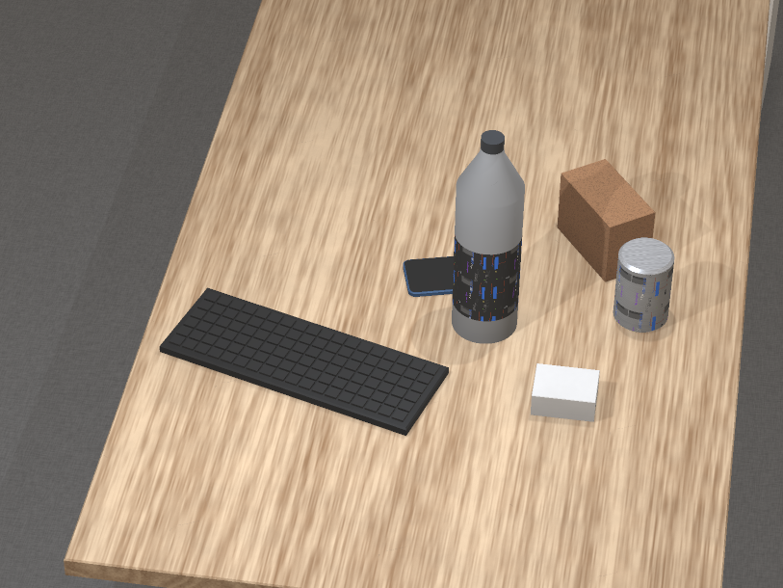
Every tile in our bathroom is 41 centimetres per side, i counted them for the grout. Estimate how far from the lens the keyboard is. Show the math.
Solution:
True span ≈ 35.7 cm
Edge pixels: (181, 319), (428, 402)
Span in pixels = sqrt((428 - 181)^2 + (402 - 319)^2) = 261 px
Focal length ≈ 2470 px
Distance = focal length * true span / span in pixels = 2470 * 35.7 / 261 = 337.9 cm
